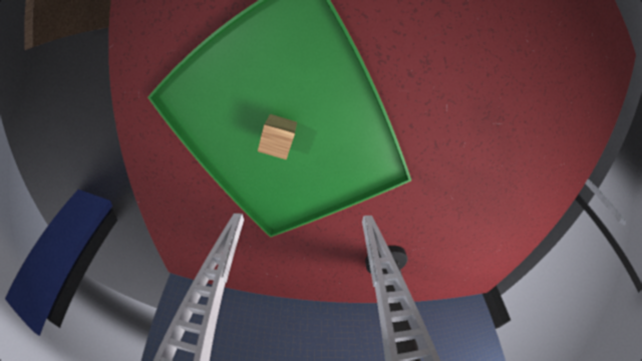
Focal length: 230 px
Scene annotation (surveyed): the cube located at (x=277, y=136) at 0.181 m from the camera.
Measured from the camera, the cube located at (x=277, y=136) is 0.181 m away.
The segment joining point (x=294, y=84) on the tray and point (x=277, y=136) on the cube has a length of 0.047 m.
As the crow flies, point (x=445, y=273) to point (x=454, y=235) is 0.129 m.
